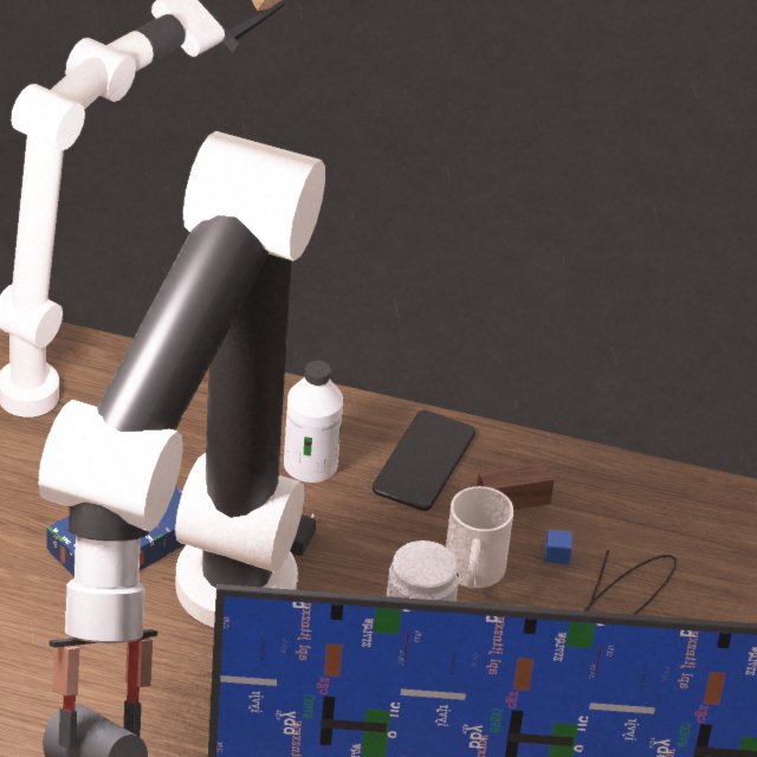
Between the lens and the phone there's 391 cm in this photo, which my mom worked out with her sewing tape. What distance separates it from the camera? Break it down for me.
Distance from the camera = 391.0 cm (from the question)
Answer: 391.0 cm
